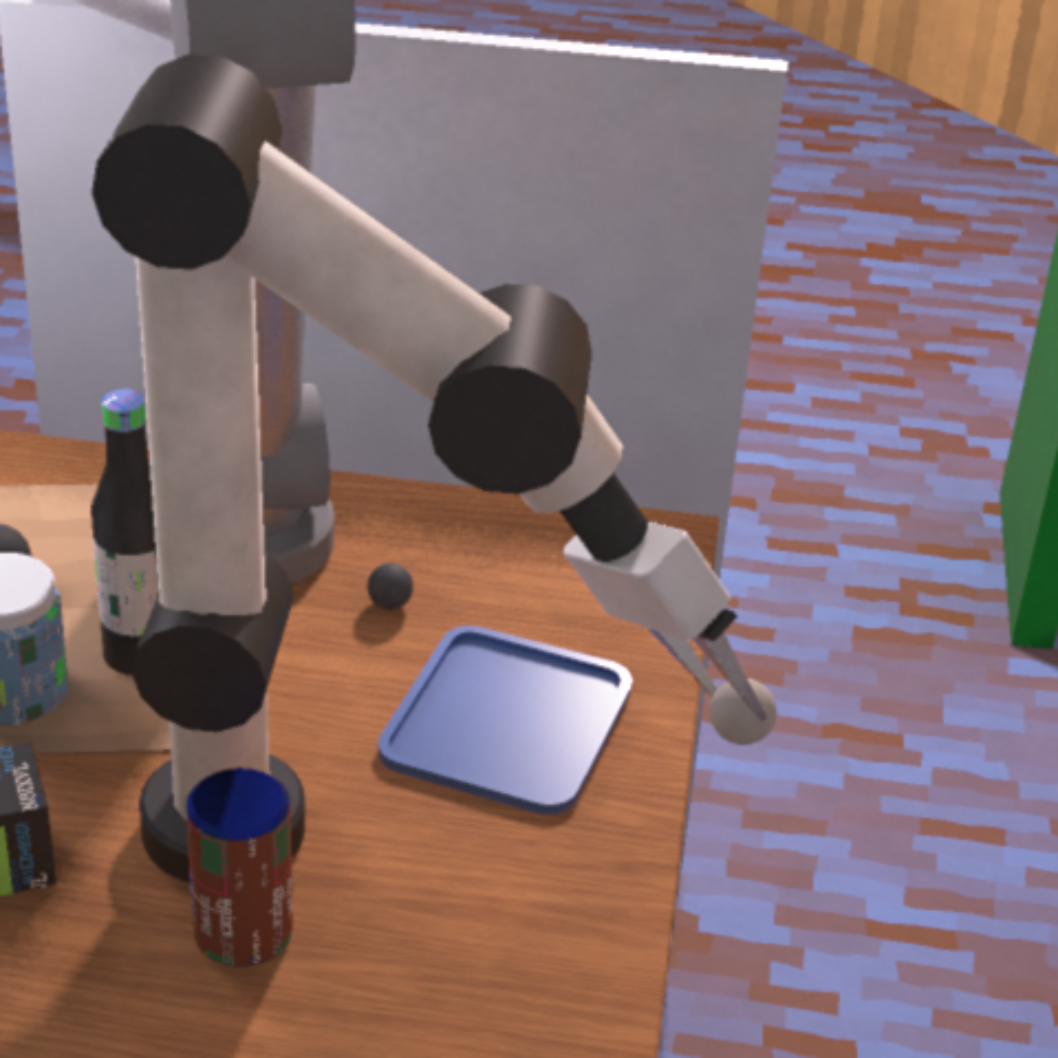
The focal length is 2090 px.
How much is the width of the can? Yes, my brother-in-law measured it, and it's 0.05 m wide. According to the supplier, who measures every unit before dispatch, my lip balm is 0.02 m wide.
0.05 m

